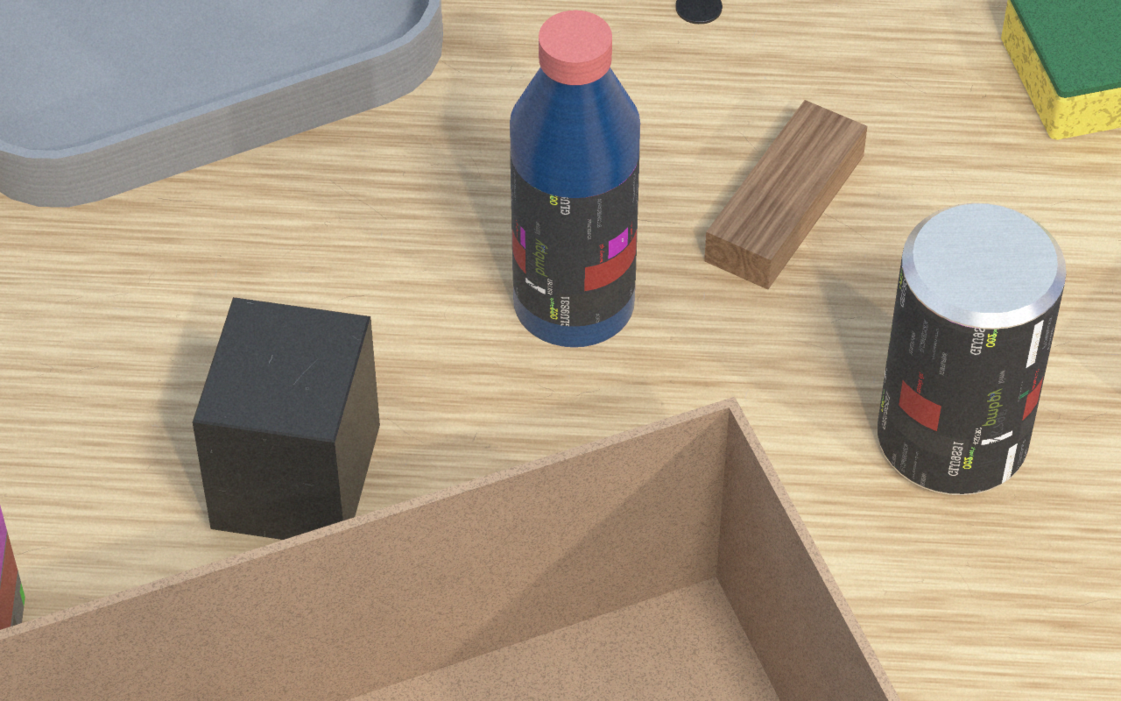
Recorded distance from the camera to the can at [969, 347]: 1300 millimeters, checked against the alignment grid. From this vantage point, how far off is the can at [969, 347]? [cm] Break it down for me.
Distance = 130.0 cm (from the question)
No estimate is needed, so the answer is 130.0 cm.
